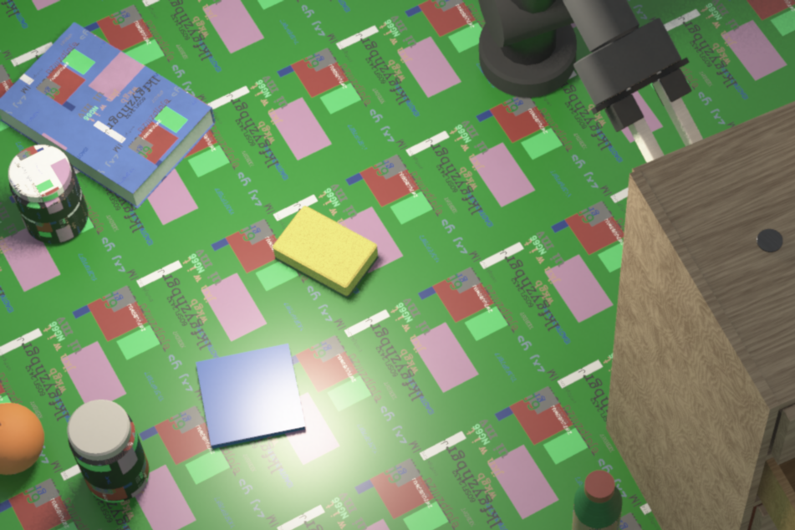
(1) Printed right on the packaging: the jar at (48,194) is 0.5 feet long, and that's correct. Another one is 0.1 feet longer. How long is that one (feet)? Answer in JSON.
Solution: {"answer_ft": 0.6}
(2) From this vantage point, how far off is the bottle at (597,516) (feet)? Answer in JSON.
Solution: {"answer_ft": 9.2}
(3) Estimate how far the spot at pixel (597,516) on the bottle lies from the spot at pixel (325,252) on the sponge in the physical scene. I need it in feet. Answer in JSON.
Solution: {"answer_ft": 2}
